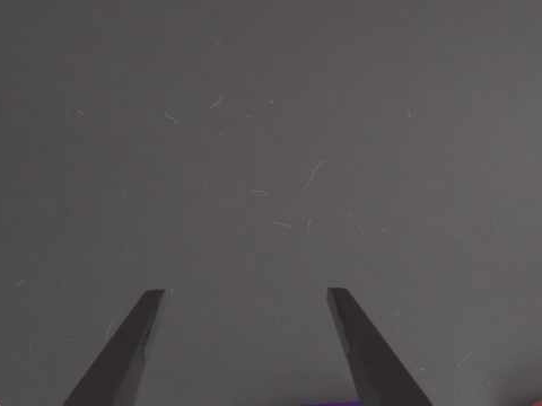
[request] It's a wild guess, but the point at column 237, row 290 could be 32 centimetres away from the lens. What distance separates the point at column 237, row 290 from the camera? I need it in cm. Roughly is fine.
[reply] 25 centimetres.
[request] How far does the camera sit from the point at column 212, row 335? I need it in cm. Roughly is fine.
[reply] It's about 26 centimetres away.
